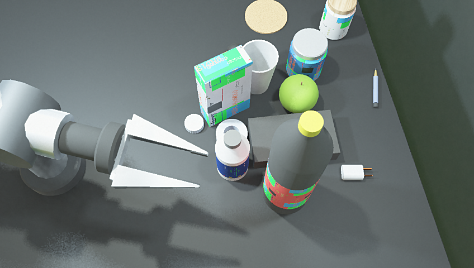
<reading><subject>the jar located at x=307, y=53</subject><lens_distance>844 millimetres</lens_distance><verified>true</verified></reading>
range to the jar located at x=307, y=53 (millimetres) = 844
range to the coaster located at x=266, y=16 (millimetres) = 1001
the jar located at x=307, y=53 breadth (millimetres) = 71
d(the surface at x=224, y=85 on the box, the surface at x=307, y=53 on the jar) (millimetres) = 188
